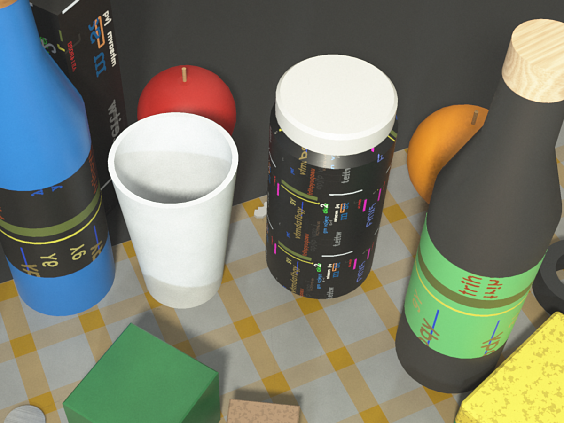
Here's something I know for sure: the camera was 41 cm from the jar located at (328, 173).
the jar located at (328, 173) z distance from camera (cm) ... 41
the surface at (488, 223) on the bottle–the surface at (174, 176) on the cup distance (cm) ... 18
